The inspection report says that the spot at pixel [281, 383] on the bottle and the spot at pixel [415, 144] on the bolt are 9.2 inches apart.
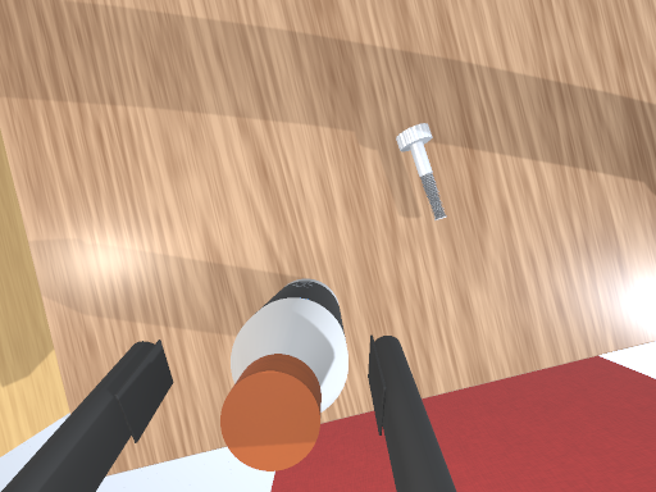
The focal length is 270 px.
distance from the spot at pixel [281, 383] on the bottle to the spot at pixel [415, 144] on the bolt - 9.2 inches
